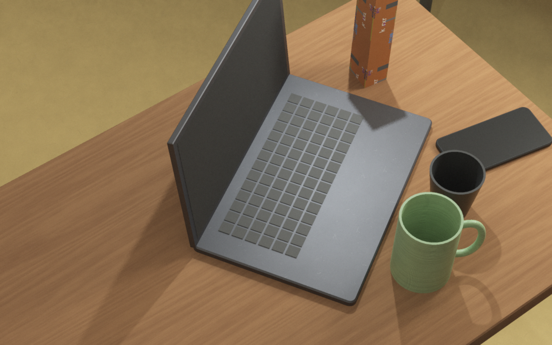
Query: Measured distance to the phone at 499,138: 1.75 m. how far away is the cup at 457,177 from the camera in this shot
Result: It's 1.67 m away.
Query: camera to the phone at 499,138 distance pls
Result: From what you told me, 1.75 m.
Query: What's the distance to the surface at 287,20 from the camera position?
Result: That's 2.85 m.
